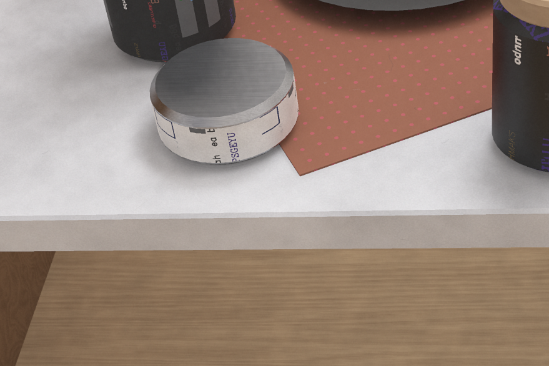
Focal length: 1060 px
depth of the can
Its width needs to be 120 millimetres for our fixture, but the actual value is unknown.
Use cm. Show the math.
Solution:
Real size ≈ 8.2 cm
Edges: (154, 114), (295, 88)
Apparent size = √((295 − 154)² + (114 − 88)²) = 143 px
Depth = focal length × real size / apparent size = 1060 × 8.2 / 143 = 60.8 cm
